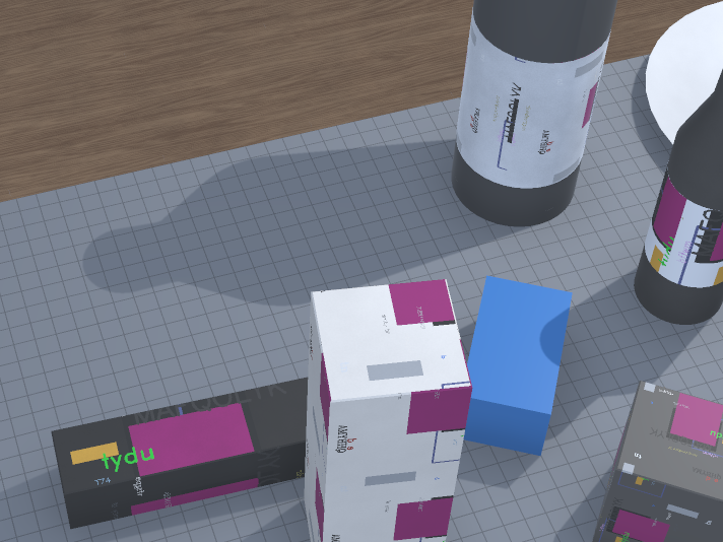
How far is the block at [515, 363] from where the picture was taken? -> 37.7 inches
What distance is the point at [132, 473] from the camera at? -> 35.5 inches
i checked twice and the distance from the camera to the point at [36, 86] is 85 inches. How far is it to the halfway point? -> 42.5 inches
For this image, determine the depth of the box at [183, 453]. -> 33.3 inches
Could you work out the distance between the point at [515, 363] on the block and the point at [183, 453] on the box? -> 7.6 inches
